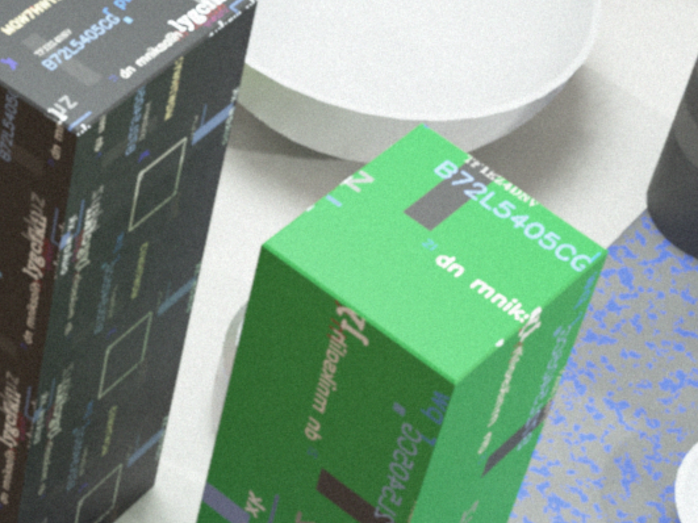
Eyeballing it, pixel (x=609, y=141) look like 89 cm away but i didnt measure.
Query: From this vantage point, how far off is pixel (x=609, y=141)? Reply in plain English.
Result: I'd say 103.8 cm.
